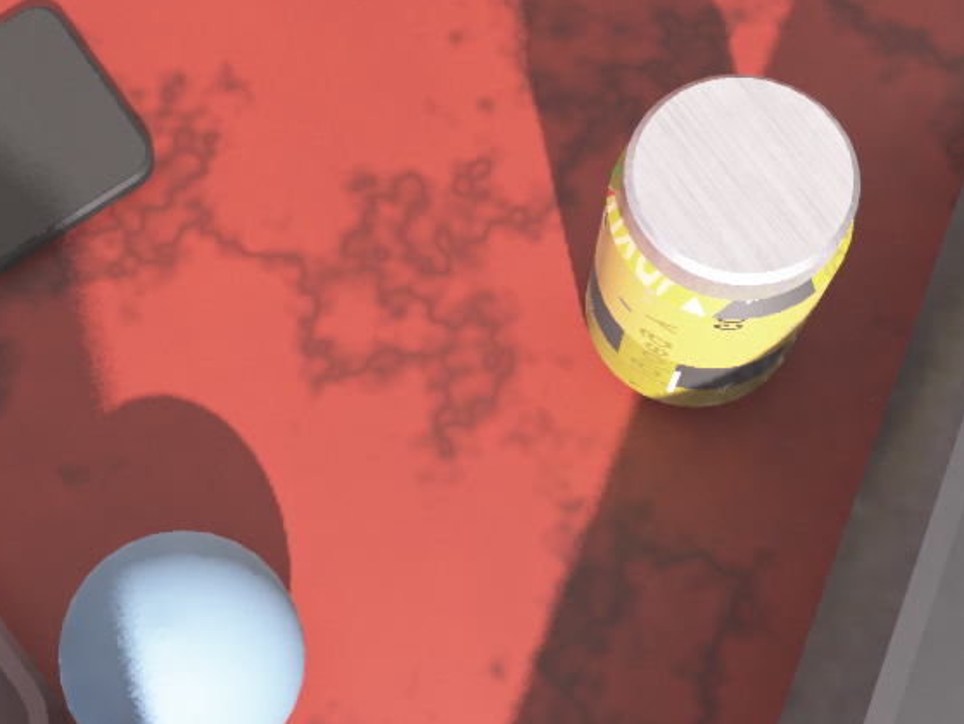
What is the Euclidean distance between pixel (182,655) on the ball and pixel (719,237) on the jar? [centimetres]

16.9 cm

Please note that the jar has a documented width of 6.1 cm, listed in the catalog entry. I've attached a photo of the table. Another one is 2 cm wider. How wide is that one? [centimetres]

8.1 cm

